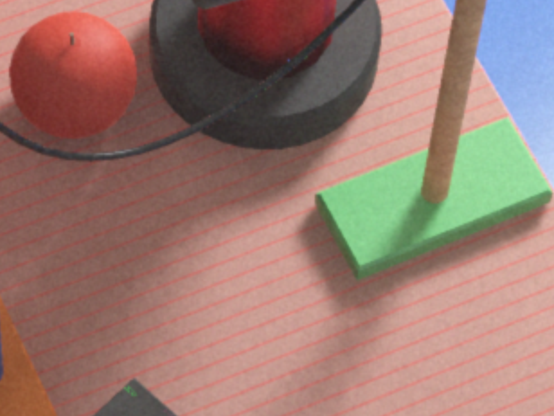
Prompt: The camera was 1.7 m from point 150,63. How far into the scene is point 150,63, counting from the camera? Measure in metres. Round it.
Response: 1.7 m

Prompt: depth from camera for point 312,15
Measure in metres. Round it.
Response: Approximately 1.6 m

